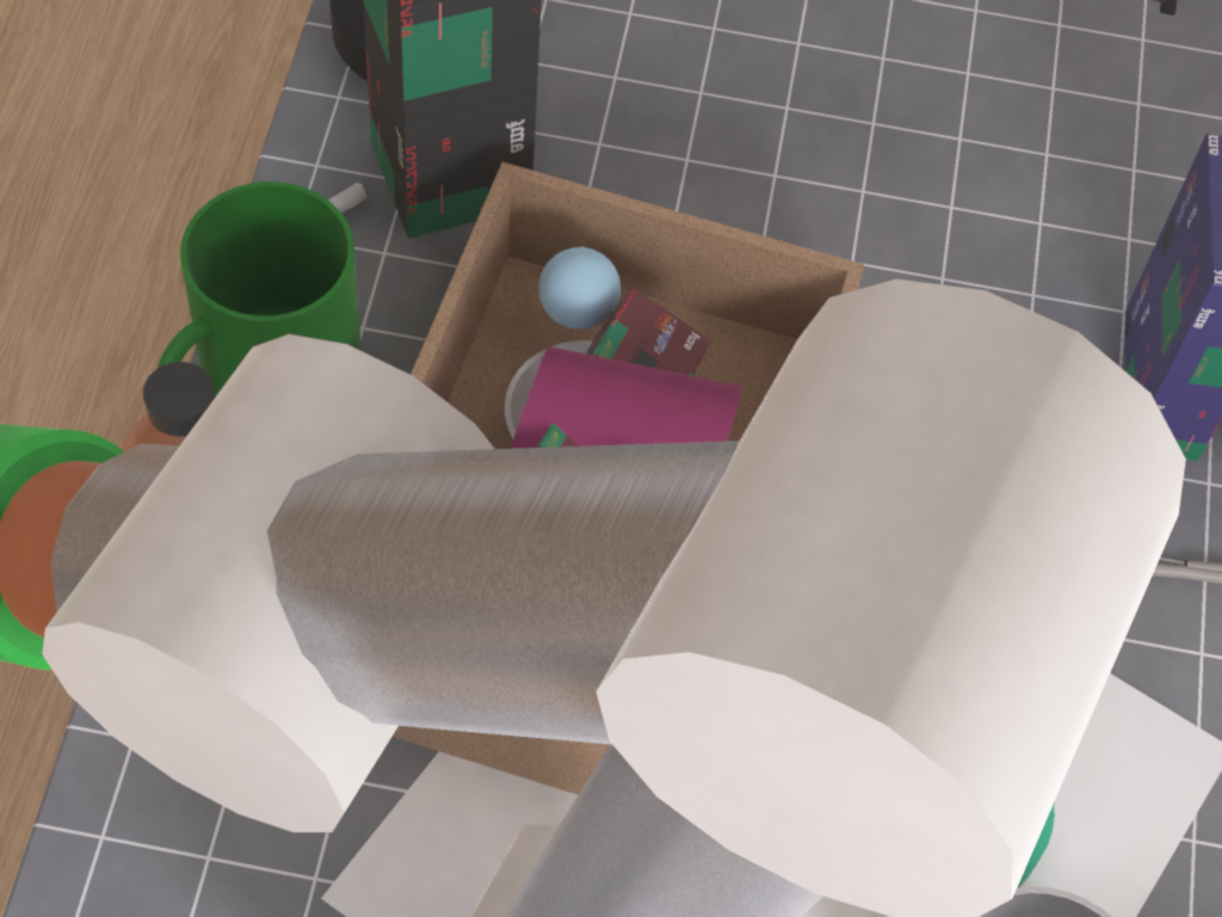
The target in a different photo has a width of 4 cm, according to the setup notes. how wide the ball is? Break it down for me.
Distance from the camera ≈ 113.3 cm
Opposite edges: (539, 288), (619, 288)
Apparent size = 619 - 539 = 80 px
Focal length ≈ 2180 px
Actual size = distance from the camera * apparent size / focal length = 113.3 * 80 / 2180 = 4.2 cm
